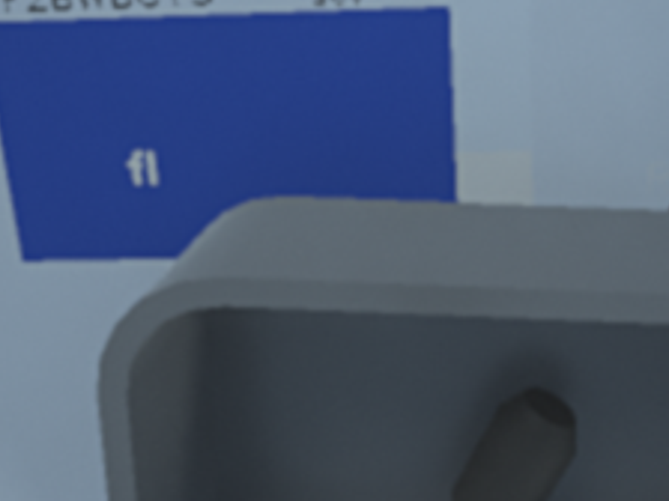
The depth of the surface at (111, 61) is 20.8 centimeters.
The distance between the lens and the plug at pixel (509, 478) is 20.3 centimeters.
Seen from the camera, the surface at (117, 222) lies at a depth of 22.4 centimeters.
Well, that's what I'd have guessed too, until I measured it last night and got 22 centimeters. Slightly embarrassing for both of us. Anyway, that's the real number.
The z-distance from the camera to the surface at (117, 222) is 22 centimeters.
